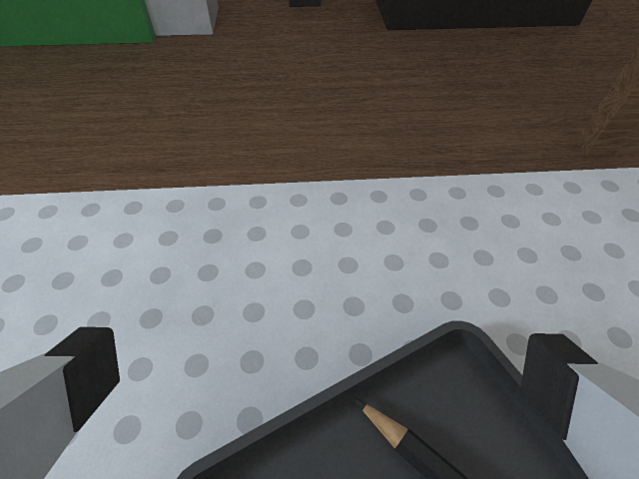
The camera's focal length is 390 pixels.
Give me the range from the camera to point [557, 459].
15.3 centimeters

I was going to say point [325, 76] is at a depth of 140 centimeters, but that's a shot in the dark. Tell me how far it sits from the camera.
150.3 centimeters

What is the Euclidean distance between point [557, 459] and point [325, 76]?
153.1 centimeters

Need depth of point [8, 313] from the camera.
19.3 centimeters

